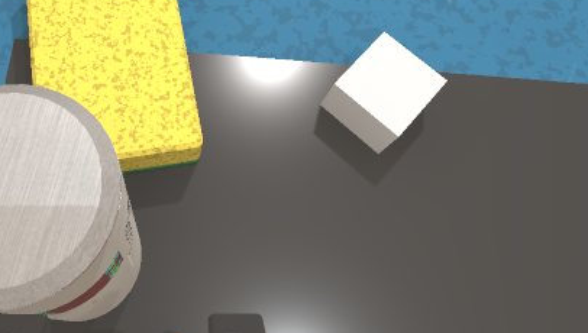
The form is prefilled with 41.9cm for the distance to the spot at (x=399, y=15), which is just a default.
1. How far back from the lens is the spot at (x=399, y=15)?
31.5cm
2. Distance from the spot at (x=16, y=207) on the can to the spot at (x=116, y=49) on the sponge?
14cm
